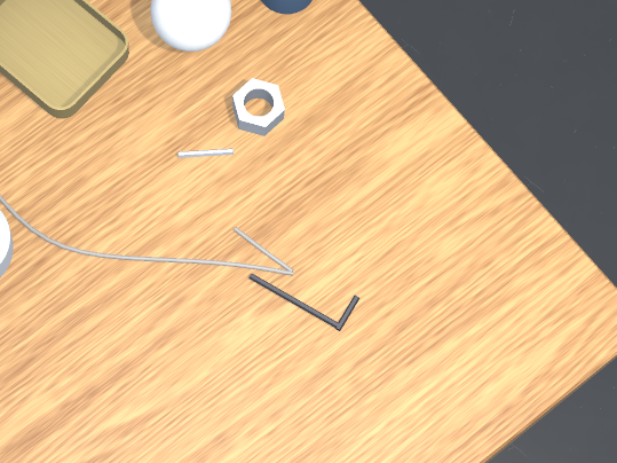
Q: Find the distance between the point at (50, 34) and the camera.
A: Around 1.59 m.
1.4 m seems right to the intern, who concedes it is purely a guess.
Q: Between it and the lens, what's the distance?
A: Around 1.59 m.
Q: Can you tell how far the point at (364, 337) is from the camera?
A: Around 1.52 m.
